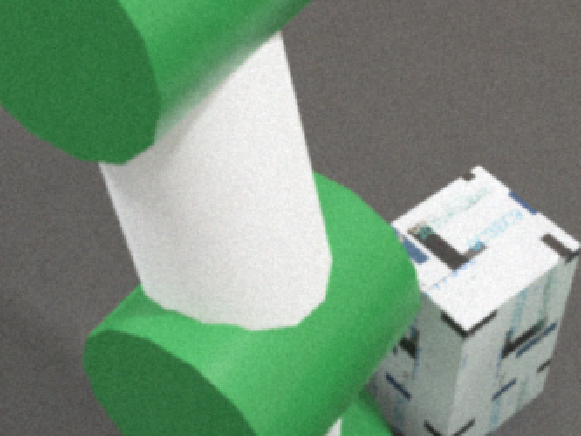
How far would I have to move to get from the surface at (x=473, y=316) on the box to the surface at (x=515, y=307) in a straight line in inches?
approximately 1.2 inches
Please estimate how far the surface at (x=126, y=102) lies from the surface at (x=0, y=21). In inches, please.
approximately 2.1 inches
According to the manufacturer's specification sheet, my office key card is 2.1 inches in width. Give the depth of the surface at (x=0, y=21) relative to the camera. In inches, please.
approximately 16.1 inches
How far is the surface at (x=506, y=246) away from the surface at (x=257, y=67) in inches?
approximately 8.2 inches
